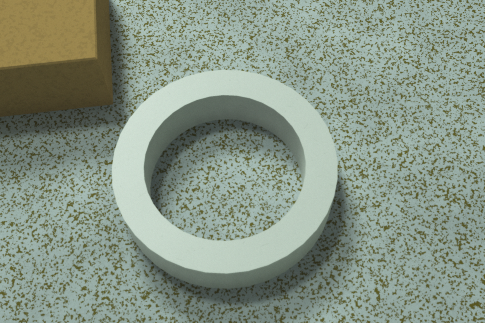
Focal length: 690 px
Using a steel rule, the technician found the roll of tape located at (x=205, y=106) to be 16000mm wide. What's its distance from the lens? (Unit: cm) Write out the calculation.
16000mm can't be right, so I'll go by the picture.
Actual span ≈ 10.5 cm
Edge pixels: (126, 224), (329, 131)
Span in pixels = sqrt((329 - 126)^2 + (224 - 131)^2) = 223 px
Depth = focal length * actual span / span in pixels = 690 * 10.5 / 223 = 32.5 cm
